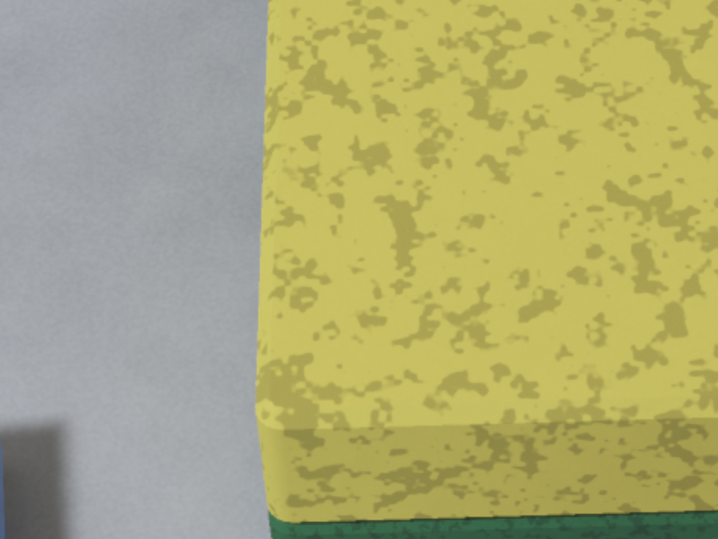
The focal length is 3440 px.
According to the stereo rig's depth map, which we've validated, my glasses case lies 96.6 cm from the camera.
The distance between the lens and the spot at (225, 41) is 52.9 cm.
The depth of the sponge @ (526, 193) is 46.6 cm.
